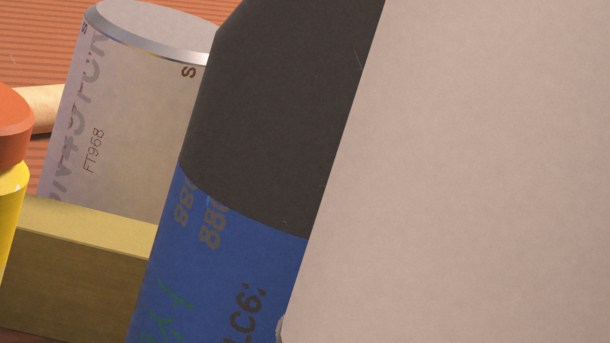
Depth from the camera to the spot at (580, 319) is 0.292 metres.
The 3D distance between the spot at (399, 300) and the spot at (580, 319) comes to 0.029 metres.
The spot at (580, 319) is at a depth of 0.292 metres.
